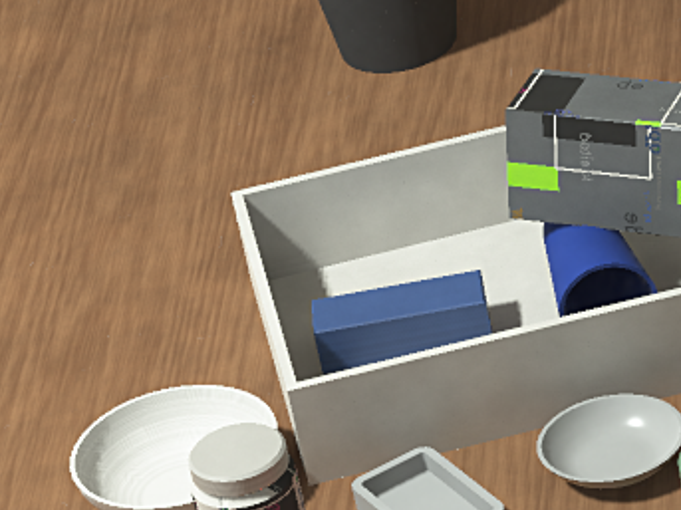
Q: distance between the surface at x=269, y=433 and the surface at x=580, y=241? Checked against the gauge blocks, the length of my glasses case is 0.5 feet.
about 1.1 feet
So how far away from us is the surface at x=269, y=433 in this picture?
about 8.8 feet
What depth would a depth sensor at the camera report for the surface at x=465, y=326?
about 9.6 feet
